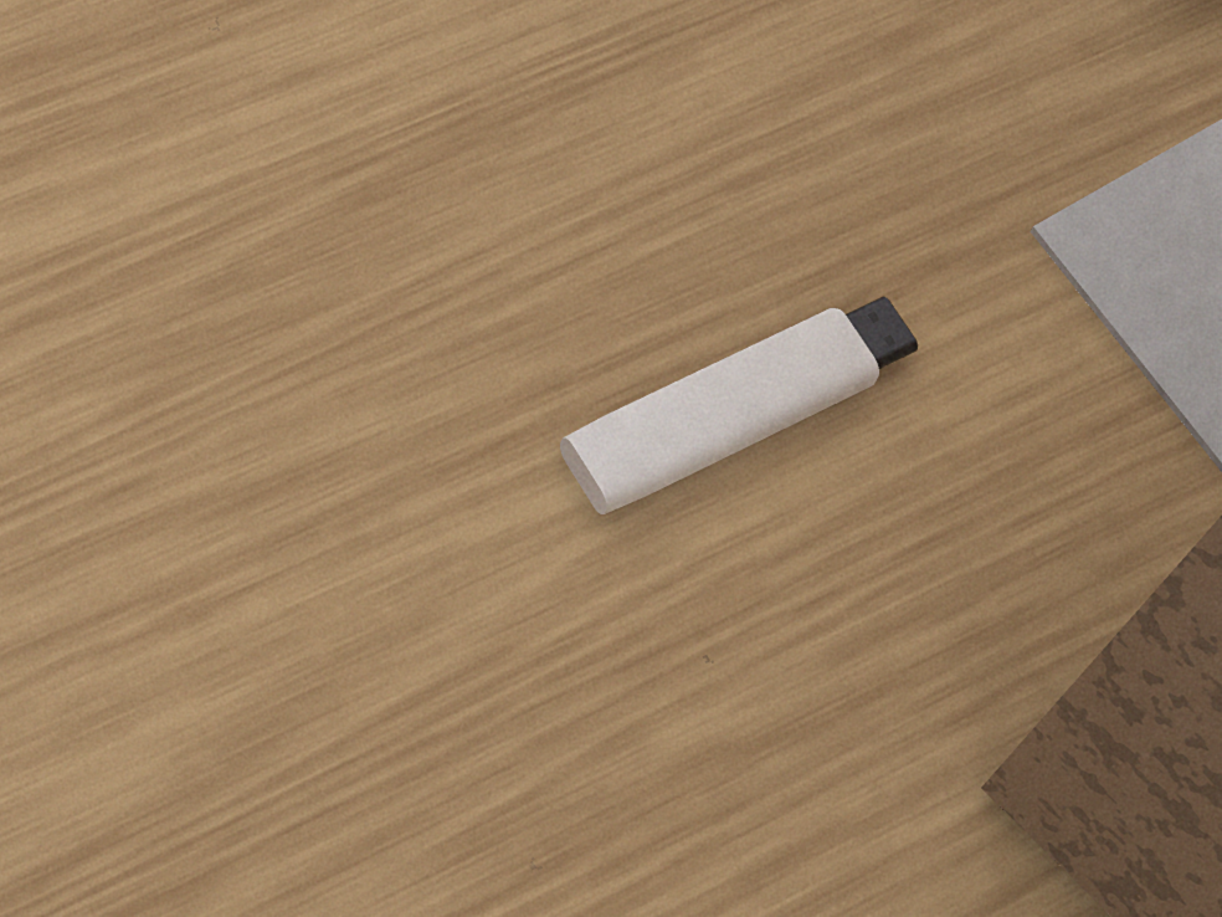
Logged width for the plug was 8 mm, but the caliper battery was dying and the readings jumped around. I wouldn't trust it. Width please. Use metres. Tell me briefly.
Approximately 0.011 m.
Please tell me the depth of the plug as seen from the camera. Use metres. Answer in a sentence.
I'd say 0.386 m.
